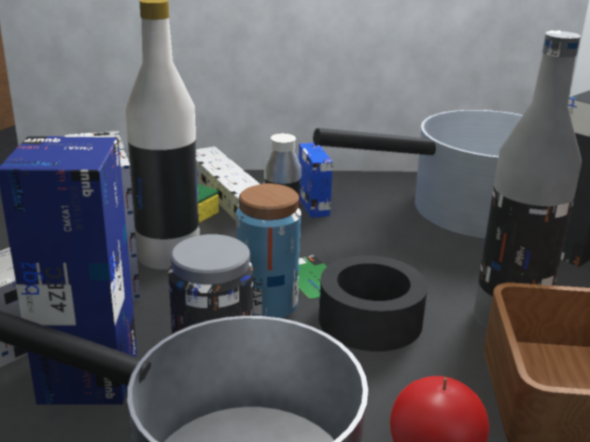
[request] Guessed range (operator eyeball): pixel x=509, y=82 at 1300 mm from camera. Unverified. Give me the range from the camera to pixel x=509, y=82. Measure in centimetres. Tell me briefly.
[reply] Approximately 131.4 cm.
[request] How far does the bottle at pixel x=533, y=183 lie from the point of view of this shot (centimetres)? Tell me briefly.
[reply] About 65.9 cm from the camera.
